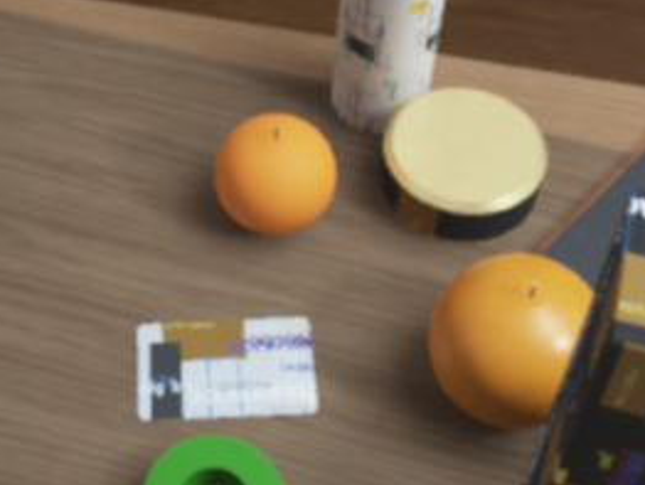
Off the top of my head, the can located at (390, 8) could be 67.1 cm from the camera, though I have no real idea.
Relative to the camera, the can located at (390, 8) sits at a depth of 70.2 cm.
